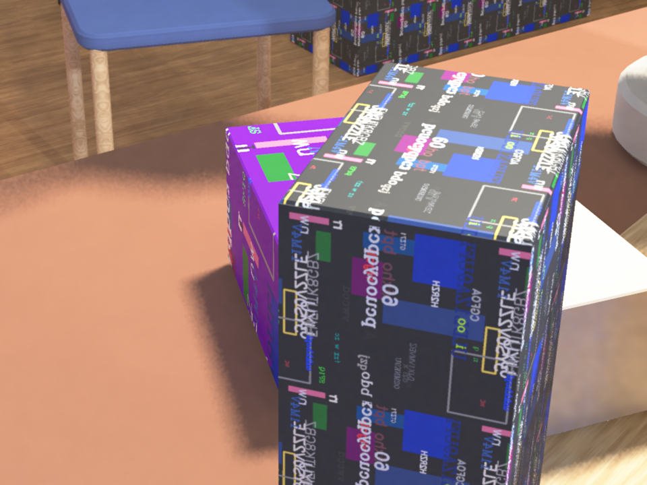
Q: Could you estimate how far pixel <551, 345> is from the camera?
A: 403 mm
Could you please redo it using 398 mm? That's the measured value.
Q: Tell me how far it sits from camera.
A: 398 mm
